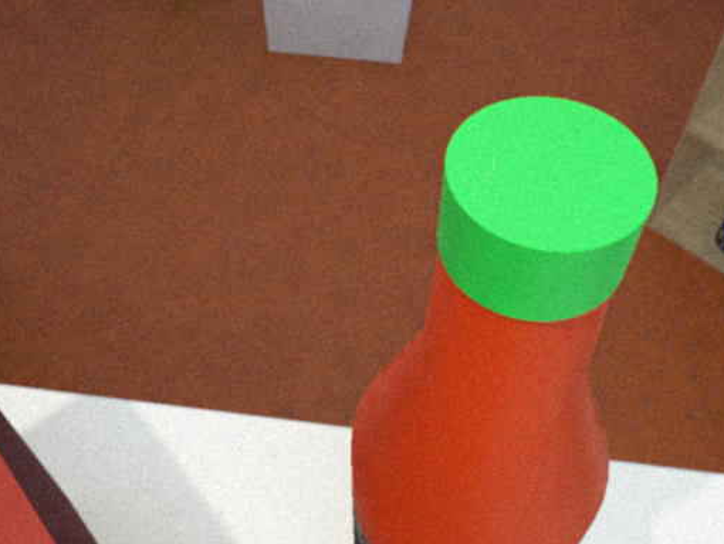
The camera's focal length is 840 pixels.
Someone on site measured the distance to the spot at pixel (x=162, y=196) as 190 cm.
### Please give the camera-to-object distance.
190 cm.

